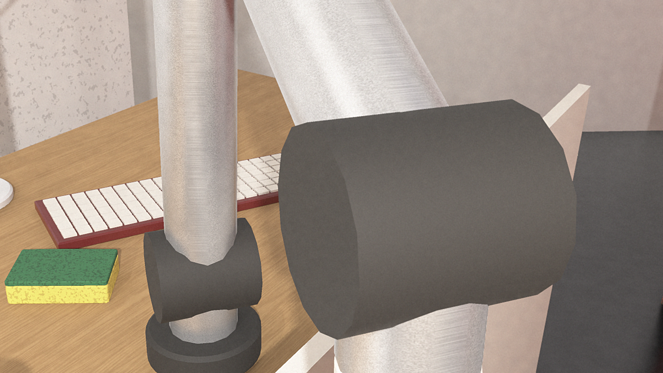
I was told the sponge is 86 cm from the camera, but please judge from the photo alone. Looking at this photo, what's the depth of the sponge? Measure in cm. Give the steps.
True span: about 11.5 cm
Endpoints: (7, 276), (117, 276)
Span in the image = 117 - 7 = 110 px
Focal length: about 780 px
Depth = focal length * true span / span in the image = 780 * 11.5 / 110 = 81.5 cm
